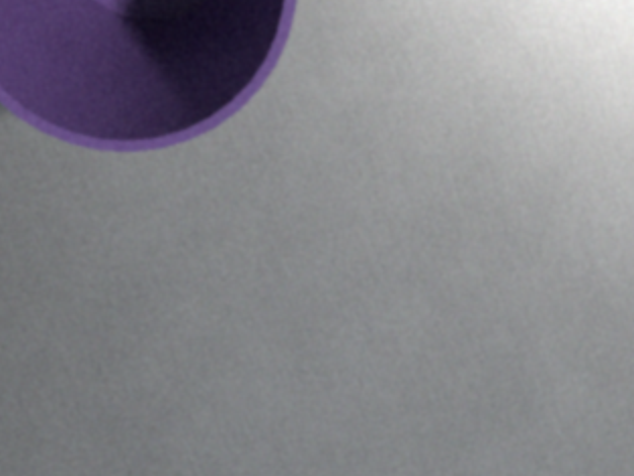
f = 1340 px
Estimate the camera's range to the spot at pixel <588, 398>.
18.3 inches
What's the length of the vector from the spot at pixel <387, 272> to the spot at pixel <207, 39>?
4.3 inches
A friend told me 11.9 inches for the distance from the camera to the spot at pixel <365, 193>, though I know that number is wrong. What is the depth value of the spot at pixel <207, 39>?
14.9 inches
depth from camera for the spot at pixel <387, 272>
17.6 inches
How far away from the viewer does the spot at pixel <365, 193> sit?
17.2 inches
